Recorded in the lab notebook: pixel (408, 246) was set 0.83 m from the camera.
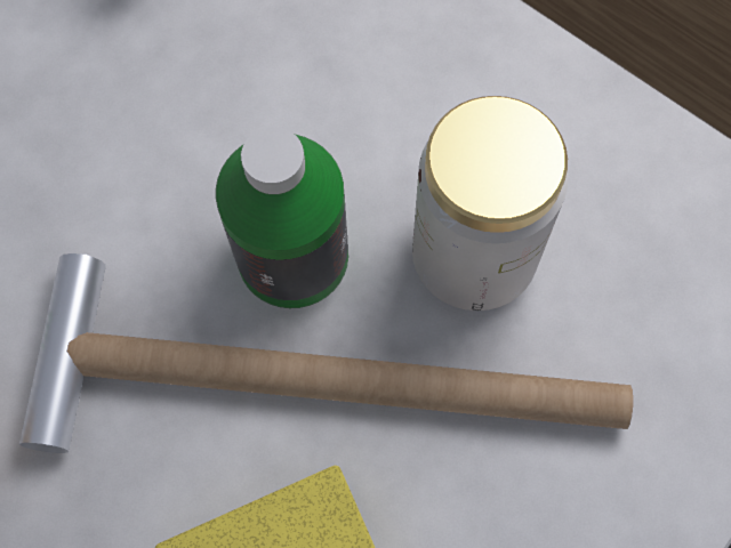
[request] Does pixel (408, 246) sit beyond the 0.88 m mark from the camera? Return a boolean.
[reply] false
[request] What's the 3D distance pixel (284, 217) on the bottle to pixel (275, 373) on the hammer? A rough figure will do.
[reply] approx. 0.13 m
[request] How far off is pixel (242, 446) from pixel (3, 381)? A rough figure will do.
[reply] approx. 0.18 m
